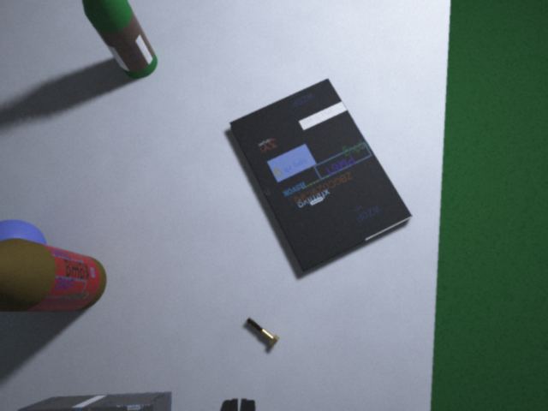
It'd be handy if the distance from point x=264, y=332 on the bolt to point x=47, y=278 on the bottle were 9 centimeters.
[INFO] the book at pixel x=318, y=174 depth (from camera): 41.7 centimeters.
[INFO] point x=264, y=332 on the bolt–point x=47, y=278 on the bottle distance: 20.1 centimeters.
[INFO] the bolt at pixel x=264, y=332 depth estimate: 37.7 centimeters.
